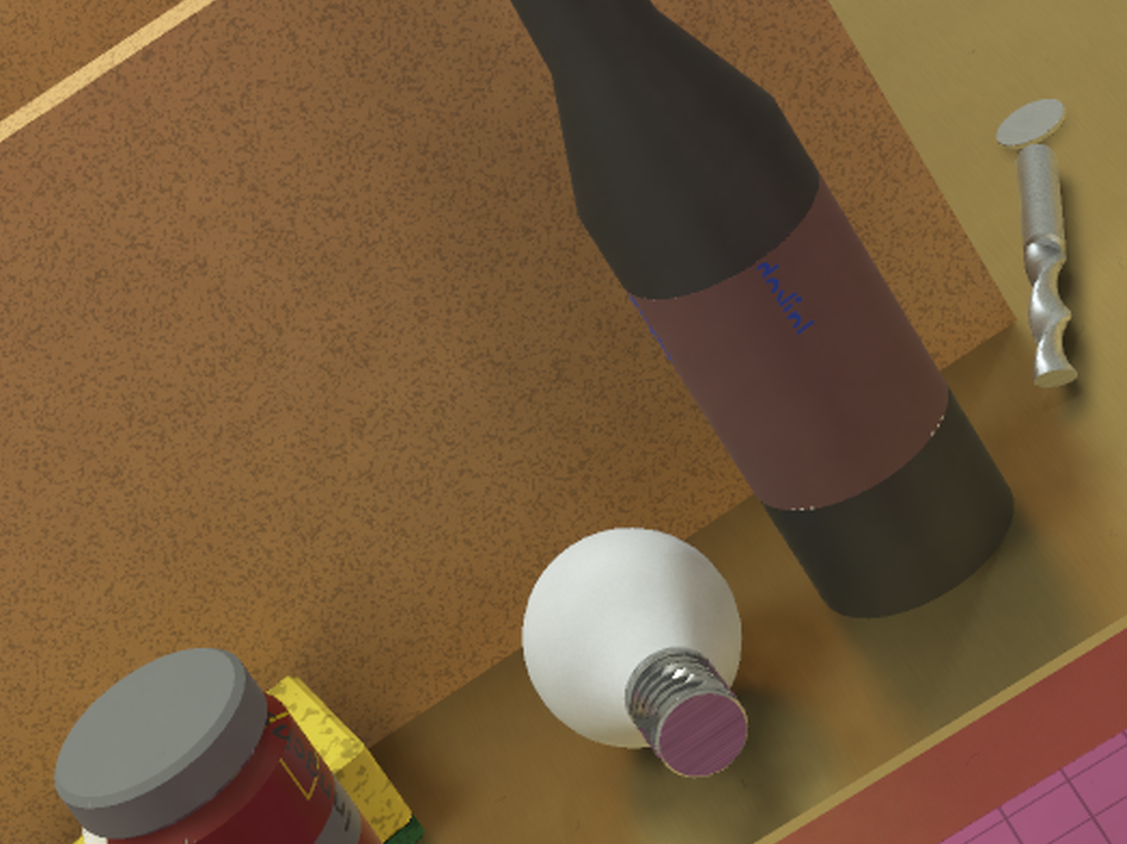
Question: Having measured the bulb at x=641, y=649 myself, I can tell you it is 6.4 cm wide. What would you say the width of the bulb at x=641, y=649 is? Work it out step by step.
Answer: Actual size = 6.4 cm (your figure)
No estimate is needed, so the answer is 6.4 cm.
